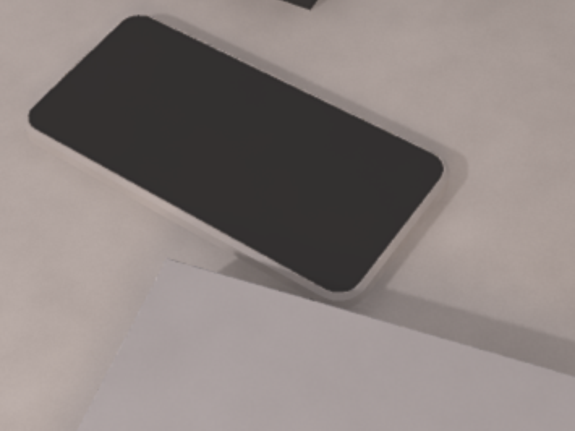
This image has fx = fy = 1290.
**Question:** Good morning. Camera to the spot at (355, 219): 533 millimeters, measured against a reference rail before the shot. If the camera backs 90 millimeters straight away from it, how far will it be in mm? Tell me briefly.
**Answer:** Going by the figure you gave, it's 623 millimeters.

